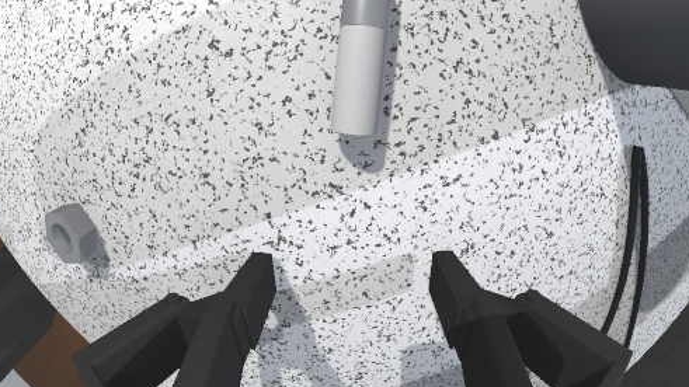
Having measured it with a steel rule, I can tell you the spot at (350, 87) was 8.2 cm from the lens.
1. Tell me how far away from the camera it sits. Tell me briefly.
The stated value is 8.2 cm.
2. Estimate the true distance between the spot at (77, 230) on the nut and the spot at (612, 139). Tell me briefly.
24.2 cm
